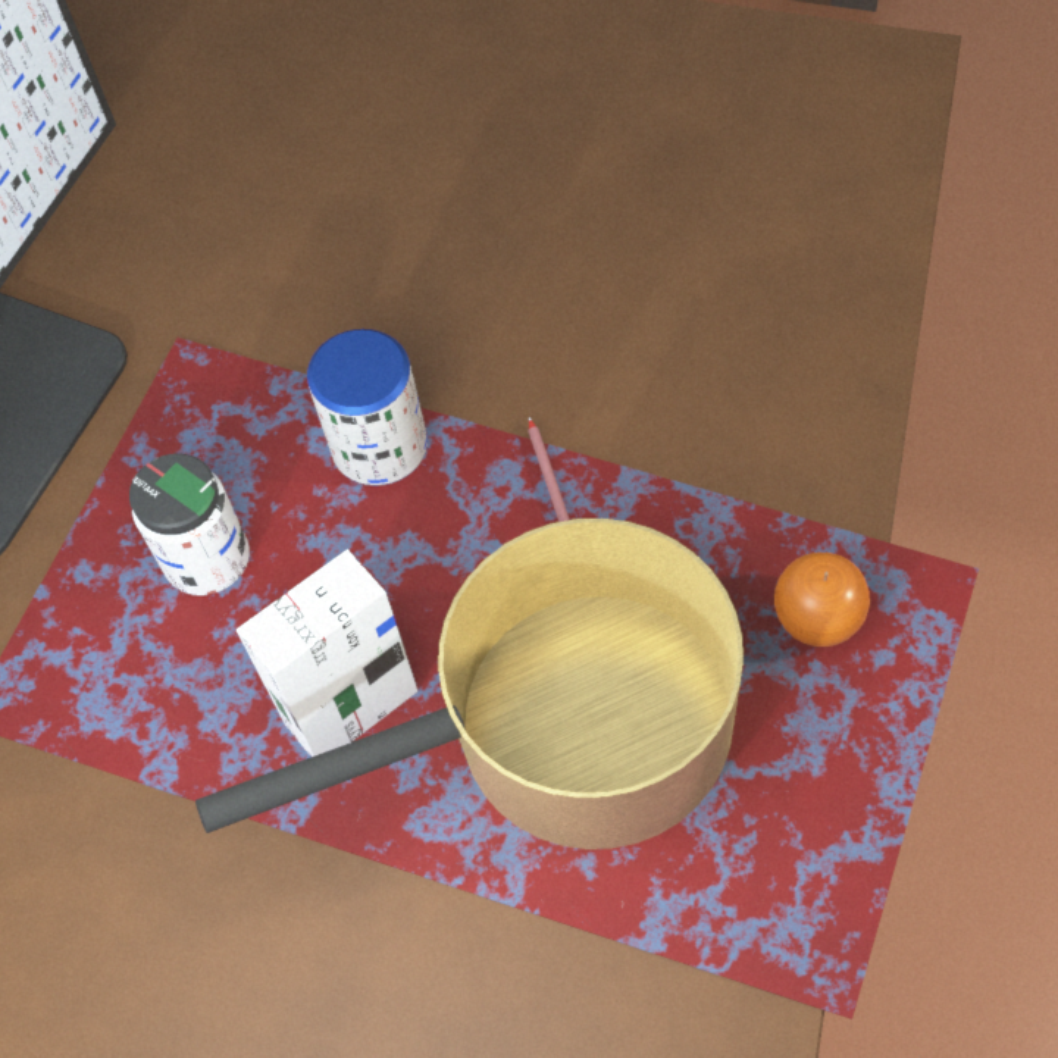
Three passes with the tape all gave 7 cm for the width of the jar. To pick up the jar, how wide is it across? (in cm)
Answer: 7 cm
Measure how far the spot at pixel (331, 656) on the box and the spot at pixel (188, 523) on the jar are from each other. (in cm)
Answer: about 18 cm
